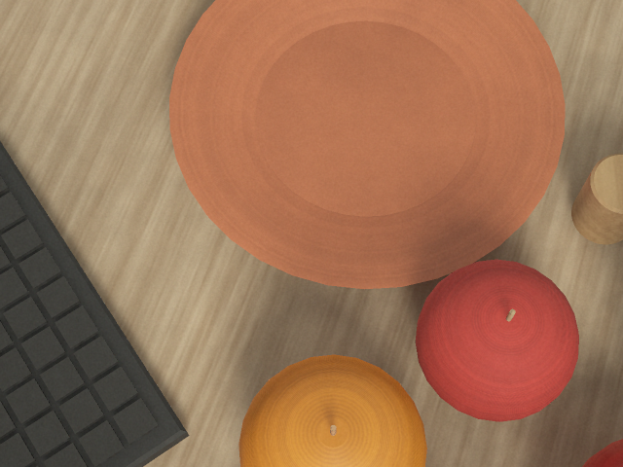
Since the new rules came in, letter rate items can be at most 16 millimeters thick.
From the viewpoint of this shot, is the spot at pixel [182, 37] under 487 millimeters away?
No.
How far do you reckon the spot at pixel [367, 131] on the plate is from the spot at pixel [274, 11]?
Approx. 90 millimeters.
